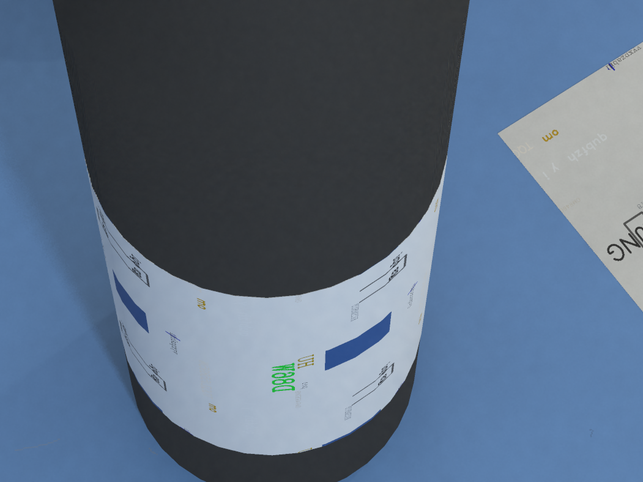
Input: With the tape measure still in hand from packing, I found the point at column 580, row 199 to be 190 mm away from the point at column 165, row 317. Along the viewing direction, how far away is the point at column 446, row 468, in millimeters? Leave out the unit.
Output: 612
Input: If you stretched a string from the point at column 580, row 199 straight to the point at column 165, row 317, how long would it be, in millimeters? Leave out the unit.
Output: 190
